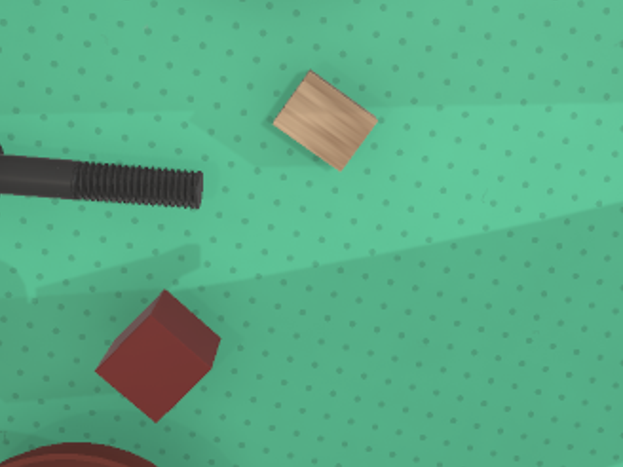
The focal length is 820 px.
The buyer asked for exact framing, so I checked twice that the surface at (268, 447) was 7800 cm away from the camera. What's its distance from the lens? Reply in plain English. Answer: Roughly 45.7 cm. The 7800 cm figure must have the wrong number or unit.
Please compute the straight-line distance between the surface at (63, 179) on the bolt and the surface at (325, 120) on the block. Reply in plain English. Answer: Somewhere around 12.8 cm.
